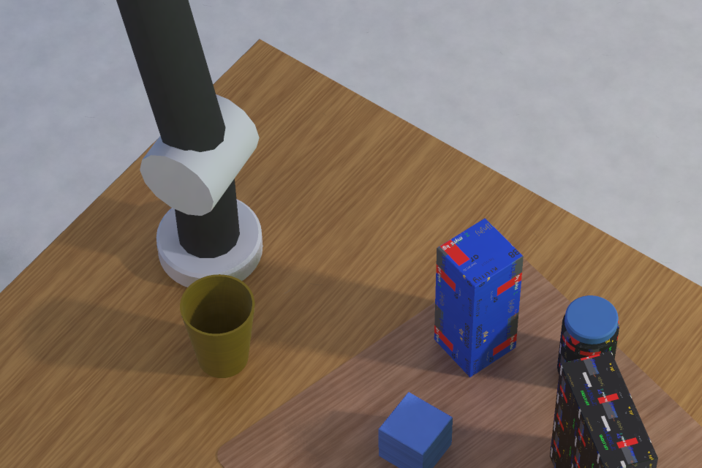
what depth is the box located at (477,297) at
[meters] 2.54 m
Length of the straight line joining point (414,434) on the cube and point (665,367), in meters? 0.35 m
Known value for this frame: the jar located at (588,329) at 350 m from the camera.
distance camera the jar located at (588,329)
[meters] 350 m can't be right. It looks like about 2.57 m.
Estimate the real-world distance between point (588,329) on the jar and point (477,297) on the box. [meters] 0.14 m
